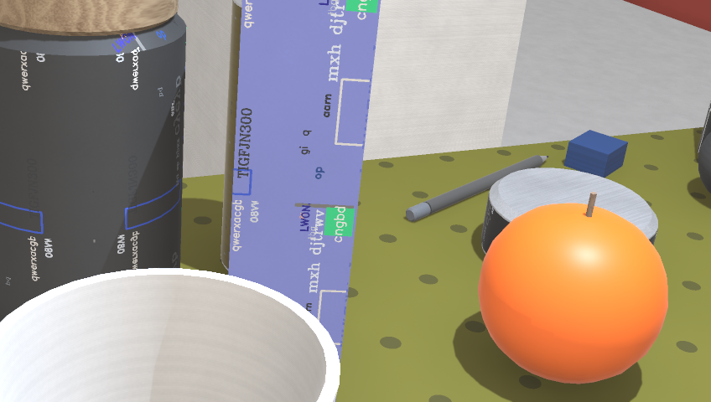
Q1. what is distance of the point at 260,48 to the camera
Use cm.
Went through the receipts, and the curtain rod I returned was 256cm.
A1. 28cm or so.

